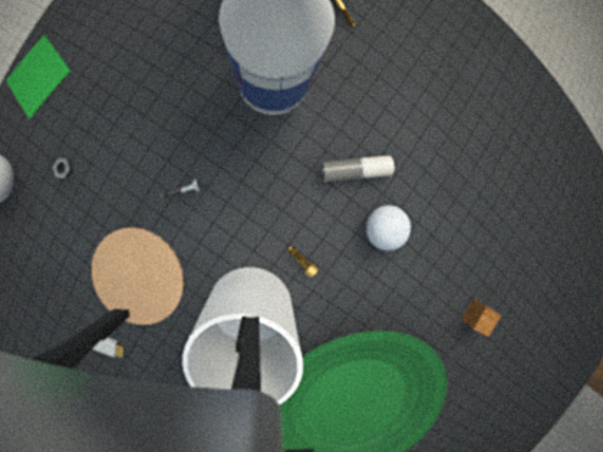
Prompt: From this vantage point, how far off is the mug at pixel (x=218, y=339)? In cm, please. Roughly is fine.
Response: Around 29 cm.

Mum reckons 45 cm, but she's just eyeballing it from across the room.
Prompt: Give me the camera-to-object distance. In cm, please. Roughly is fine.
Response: Around 29 cm.

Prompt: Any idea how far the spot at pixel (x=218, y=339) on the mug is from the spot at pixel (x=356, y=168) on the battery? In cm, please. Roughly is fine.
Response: Around 20 cm.

